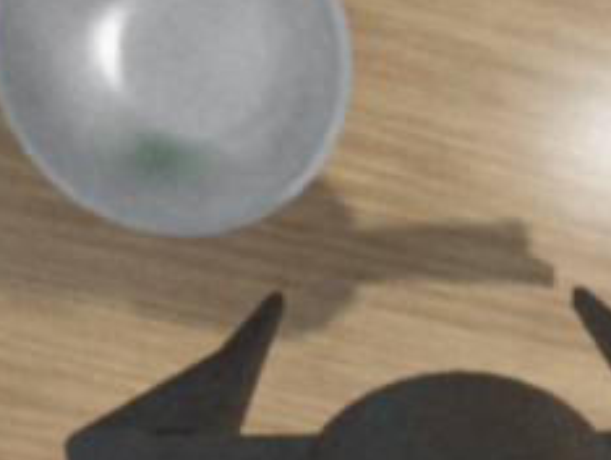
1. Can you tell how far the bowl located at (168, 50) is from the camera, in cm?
That's 15.9 cm.
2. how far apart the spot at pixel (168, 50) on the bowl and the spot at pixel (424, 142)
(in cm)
That's roughly 8.6 cm.
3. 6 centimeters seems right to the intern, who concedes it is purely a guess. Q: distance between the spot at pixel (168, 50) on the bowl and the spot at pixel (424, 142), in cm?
~8.6 cm
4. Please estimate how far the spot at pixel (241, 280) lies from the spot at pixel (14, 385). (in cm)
9.6 cm or so.
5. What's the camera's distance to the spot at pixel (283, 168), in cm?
Around 15 cm.
